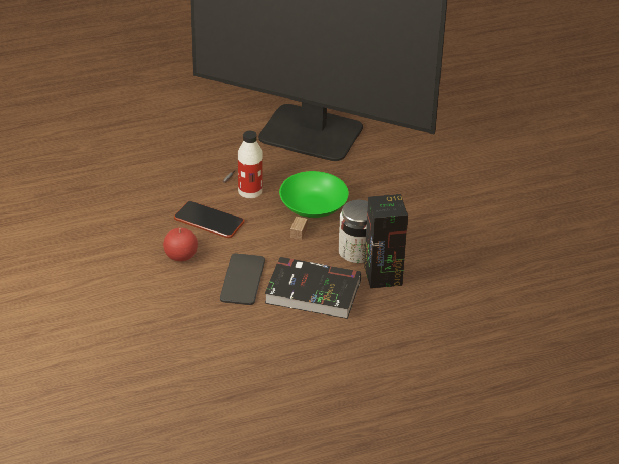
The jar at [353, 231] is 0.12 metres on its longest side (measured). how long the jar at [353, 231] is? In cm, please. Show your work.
True span = 12.0 cm (as stated)
There's nothing to calculate: the length is 12.0 cm.
